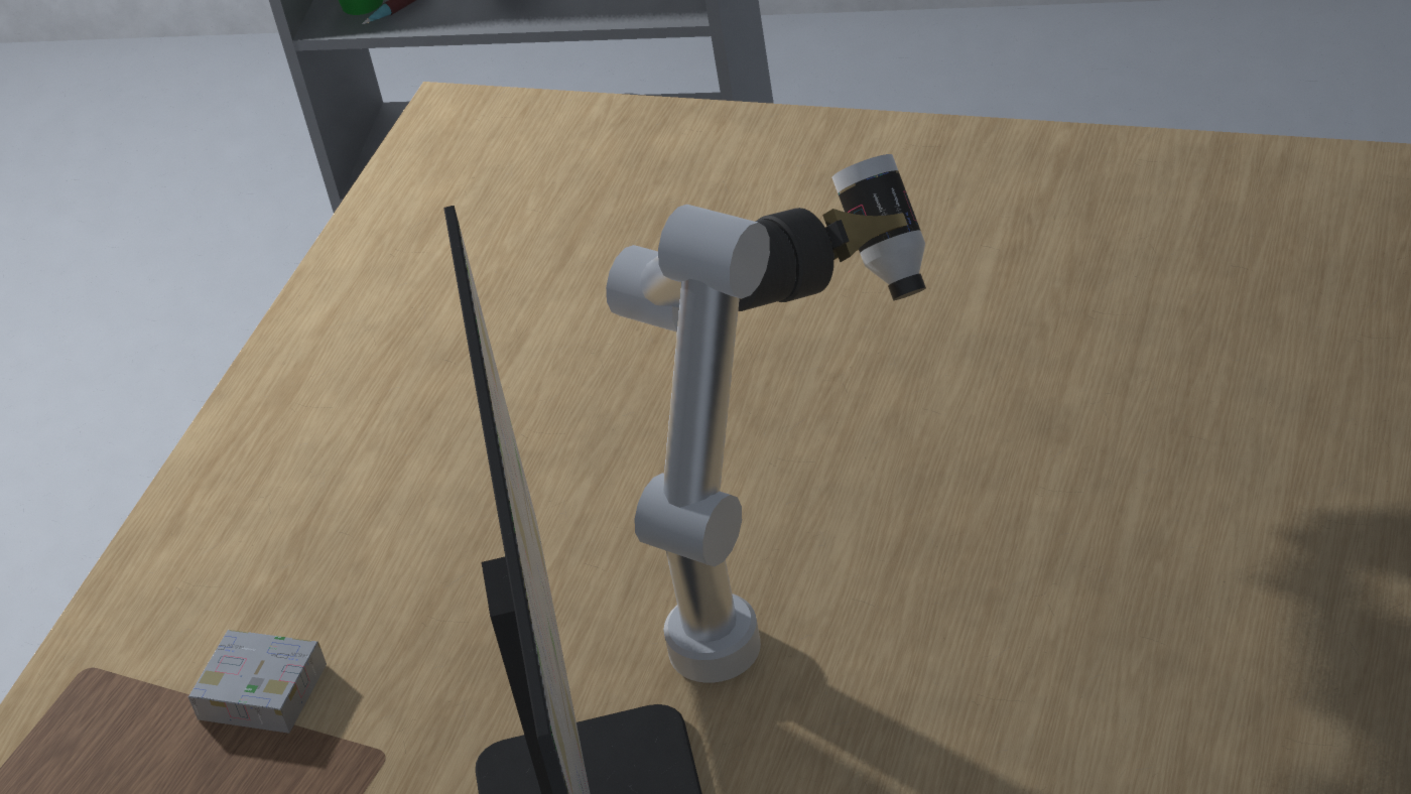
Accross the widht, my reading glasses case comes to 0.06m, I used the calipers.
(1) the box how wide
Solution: 0.09m
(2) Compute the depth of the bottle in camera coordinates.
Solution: 2.01m
